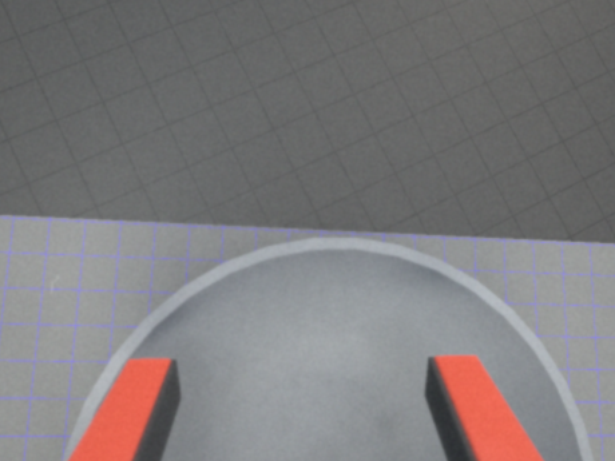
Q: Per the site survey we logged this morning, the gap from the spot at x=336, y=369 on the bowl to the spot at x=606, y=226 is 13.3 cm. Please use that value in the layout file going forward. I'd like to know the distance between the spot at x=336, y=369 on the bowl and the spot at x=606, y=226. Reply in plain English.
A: I get 13.3 cm.
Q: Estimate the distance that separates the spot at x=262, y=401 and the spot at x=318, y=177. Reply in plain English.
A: I get 8.9 cm.
